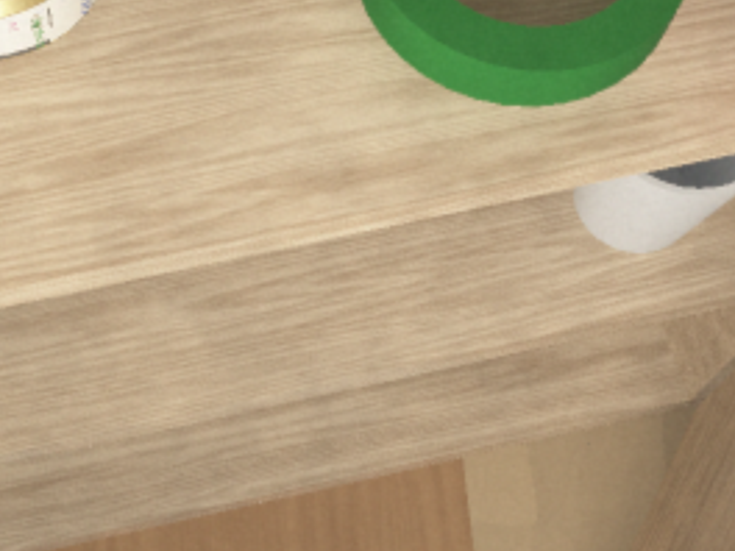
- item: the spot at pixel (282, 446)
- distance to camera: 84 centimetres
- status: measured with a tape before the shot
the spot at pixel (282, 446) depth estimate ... 84 centimetres
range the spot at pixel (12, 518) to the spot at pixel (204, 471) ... 10 centimetres
